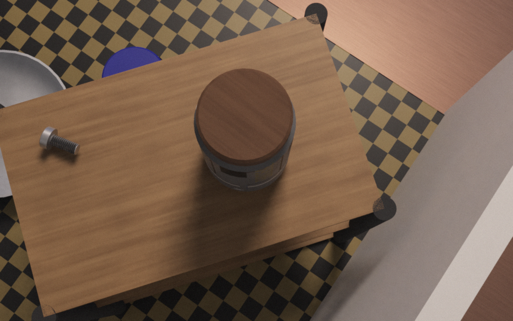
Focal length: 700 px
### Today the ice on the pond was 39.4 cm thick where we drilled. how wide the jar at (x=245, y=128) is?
7.1 cm

